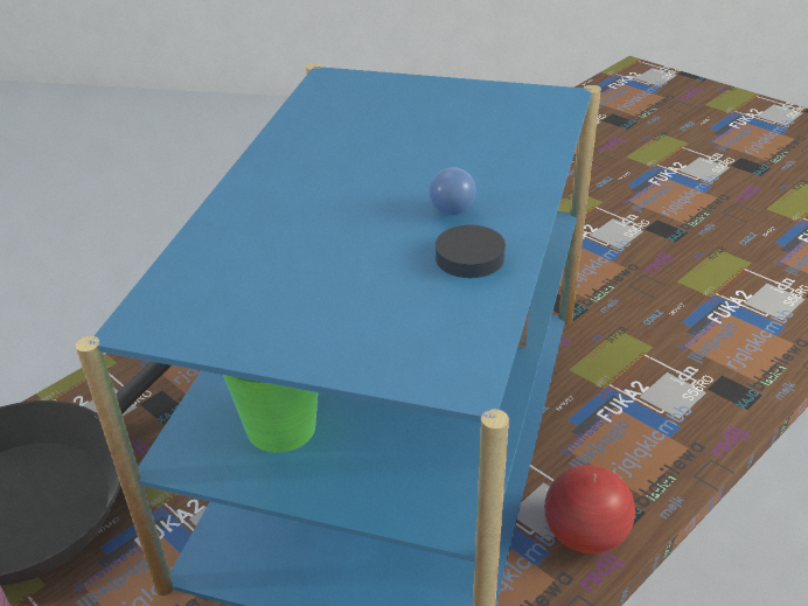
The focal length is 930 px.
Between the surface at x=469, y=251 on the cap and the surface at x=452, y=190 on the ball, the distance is 67 millimetres.
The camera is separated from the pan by 1009 millimetres.
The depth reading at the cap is 734 millimetres.
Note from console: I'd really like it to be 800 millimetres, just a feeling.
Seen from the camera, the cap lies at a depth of 734 millimetres.
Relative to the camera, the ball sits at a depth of 773 millimetres.
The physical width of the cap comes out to 54 millimetres.
